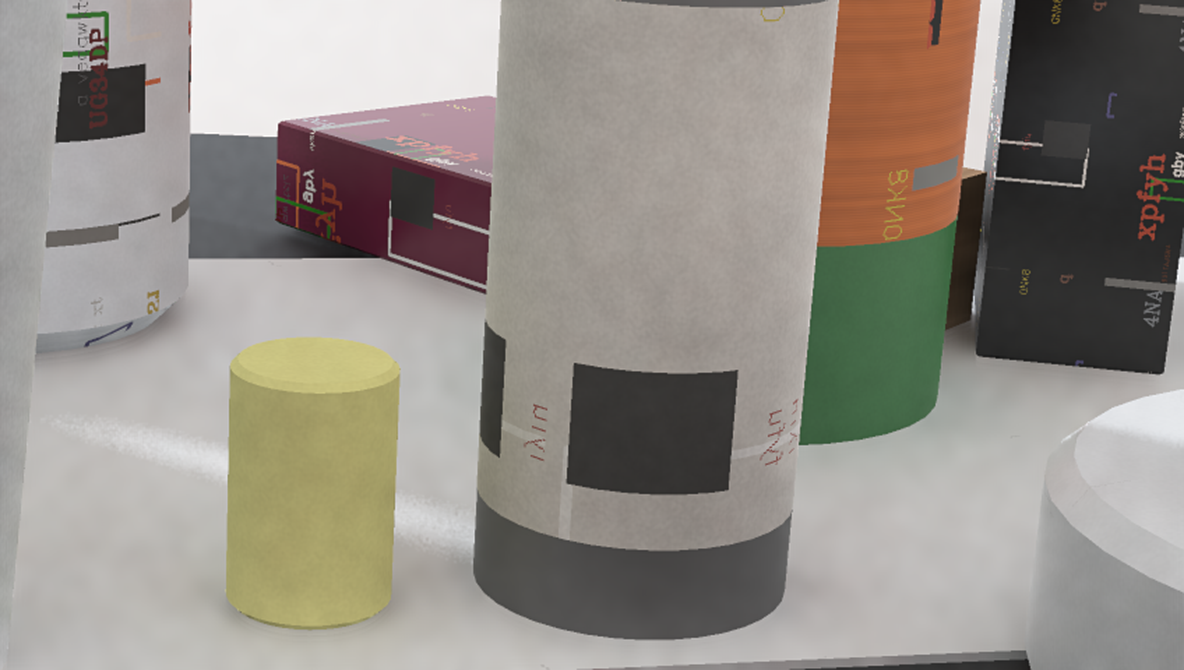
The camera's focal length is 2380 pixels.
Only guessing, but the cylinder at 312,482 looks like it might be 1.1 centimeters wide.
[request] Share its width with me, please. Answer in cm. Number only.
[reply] 2.5
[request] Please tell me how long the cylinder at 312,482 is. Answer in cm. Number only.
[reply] 4.5
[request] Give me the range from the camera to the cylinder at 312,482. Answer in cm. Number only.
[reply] 35.7
